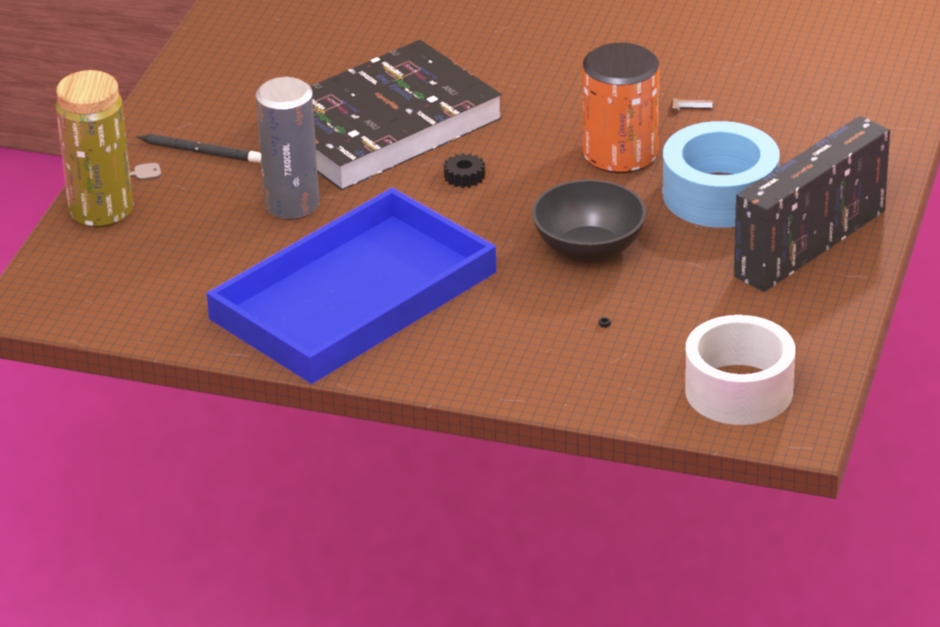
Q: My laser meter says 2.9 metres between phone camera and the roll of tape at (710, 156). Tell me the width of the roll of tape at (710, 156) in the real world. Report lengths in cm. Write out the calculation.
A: Distance from the camera = 290.0 cm (as stated)
Endpoints: (663, 174), (767, 174)
Apparent size = 767 - 663 = 104 px
Focal length ≈ 3070 px
True size = distance from the camera * apparent size / focal length = 290.0 * 104 / 3070 = 9.8 cm
